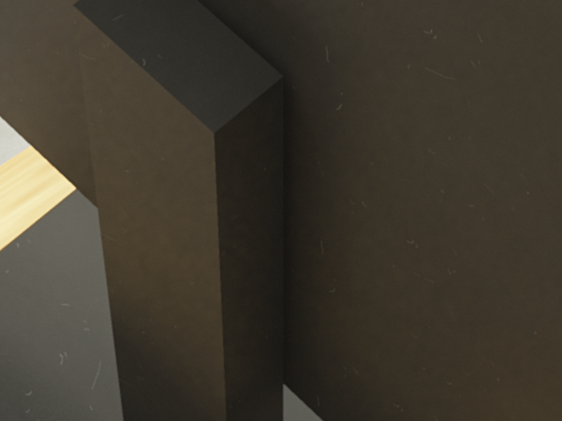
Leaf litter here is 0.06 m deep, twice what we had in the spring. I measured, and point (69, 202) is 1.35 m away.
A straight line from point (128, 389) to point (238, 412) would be 0.1 m long.
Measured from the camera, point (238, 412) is 1.17 m away.
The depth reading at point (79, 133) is 1.19 m.
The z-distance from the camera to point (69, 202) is 1.35 m.
